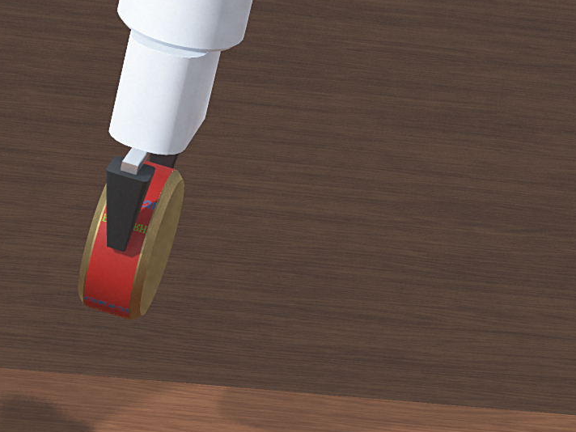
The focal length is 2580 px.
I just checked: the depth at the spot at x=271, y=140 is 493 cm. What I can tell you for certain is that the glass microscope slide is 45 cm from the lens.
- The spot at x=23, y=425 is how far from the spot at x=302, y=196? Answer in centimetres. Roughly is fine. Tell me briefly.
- Straight line: 300 cm.
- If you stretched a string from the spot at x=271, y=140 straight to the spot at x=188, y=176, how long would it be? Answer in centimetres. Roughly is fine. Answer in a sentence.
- It comes to 27 cm.
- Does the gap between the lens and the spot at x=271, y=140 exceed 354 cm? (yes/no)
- Yes
